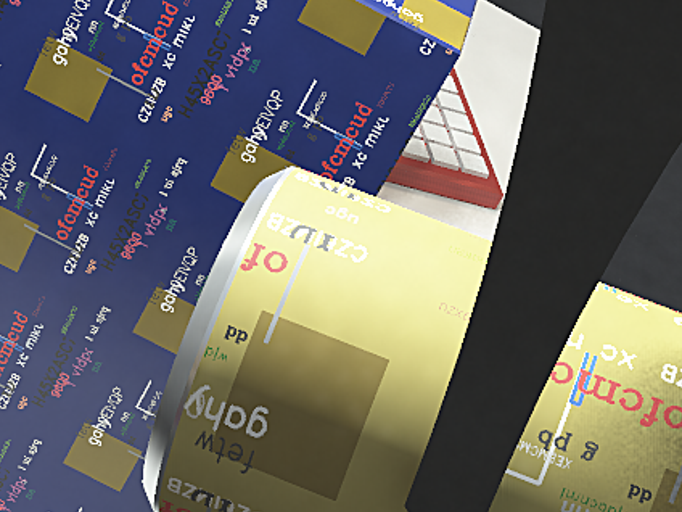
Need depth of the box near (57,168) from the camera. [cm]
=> 68.6 cm
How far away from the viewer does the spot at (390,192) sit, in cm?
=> 109.3 cm
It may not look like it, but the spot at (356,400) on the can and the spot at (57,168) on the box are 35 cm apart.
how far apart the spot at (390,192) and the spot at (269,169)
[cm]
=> 42.7 cm
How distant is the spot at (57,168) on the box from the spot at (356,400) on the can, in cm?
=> 35 cm
